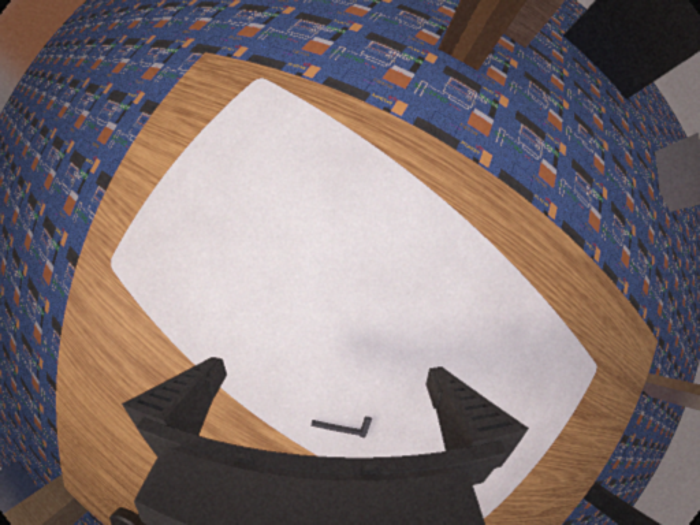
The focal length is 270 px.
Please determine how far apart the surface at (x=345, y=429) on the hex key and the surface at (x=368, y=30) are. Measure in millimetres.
around 1360 mm
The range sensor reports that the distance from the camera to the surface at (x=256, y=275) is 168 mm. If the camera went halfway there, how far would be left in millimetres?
84 mm
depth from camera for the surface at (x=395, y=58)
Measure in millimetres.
around 862 mm
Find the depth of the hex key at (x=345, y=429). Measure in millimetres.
around 158 mm
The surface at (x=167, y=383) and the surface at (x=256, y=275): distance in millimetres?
around 98 mm
